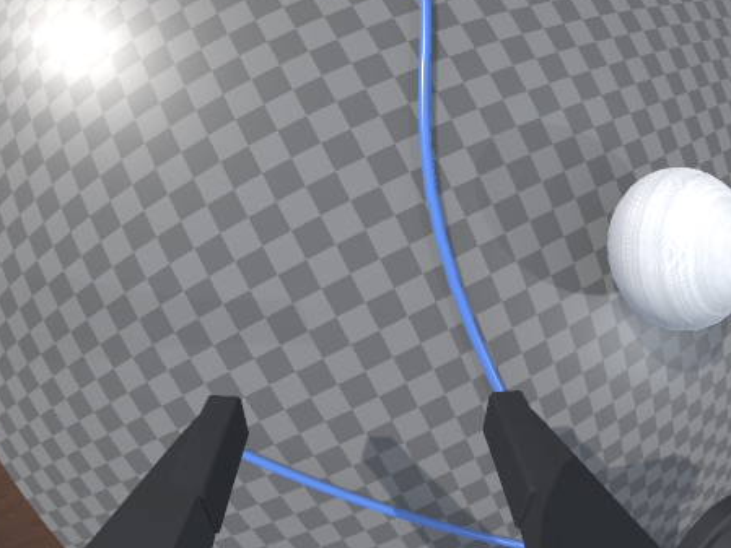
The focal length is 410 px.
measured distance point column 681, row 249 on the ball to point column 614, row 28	12.6 centimetres
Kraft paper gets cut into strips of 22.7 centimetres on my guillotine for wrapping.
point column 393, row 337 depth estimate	16.4 centimetres
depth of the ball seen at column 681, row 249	10.9 centimetres
